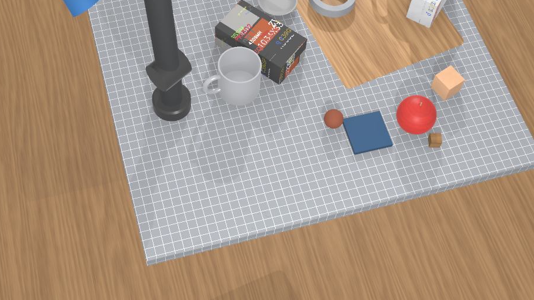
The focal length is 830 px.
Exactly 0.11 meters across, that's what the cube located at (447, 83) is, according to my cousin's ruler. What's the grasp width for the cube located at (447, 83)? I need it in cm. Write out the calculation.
Physical span = 11.0 cm (from the question)
No estimate is needed, so the answer is 11.0 cm.
